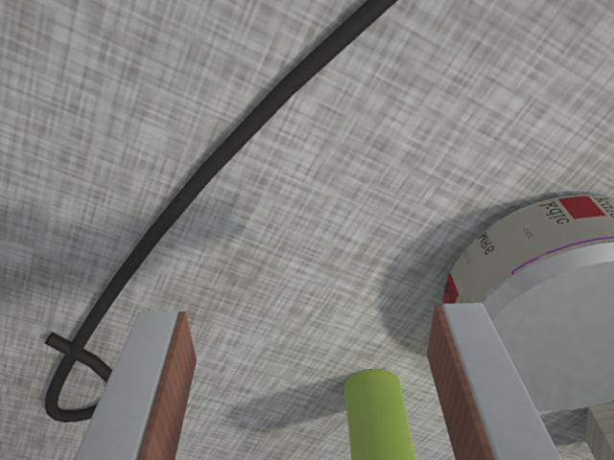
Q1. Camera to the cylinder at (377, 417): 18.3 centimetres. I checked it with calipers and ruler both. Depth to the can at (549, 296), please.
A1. 13.6 centimetres

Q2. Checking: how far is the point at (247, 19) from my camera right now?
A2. 12.1 centimetres

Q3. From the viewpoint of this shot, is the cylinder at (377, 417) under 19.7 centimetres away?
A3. Yes

